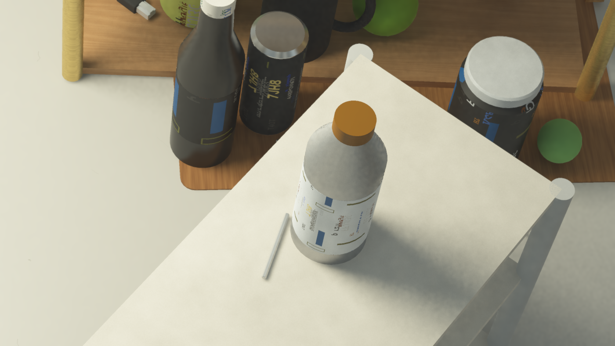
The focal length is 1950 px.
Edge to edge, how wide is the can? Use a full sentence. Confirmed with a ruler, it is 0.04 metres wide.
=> The true width of the can is 0.04 metres.
